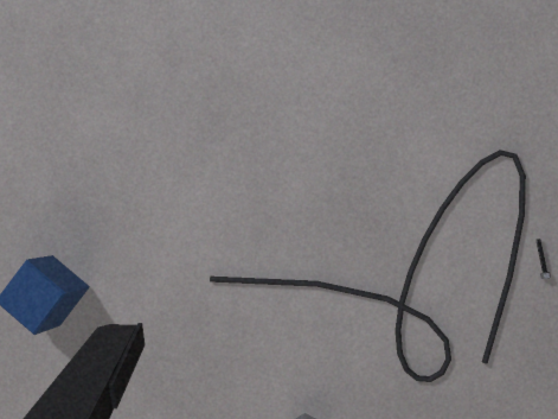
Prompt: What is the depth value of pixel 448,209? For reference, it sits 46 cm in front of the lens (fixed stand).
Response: 46 cm

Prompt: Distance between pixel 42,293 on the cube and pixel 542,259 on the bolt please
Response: 34.9 cm

